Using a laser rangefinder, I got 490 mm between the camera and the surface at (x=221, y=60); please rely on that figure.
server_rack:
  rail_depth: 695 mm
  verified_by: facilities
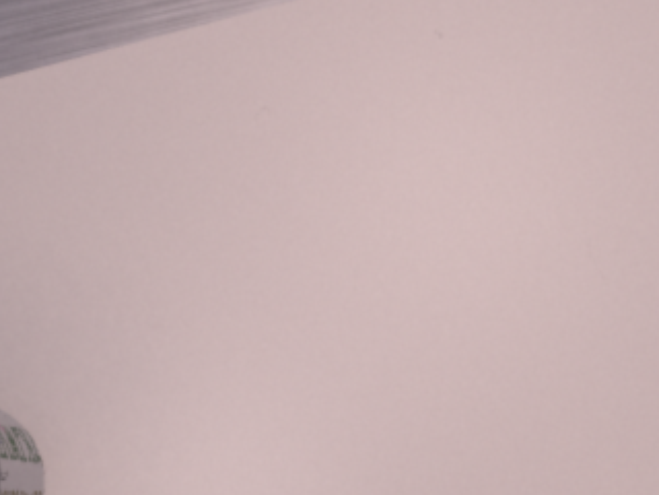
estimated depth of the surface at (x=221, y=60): 490 mm
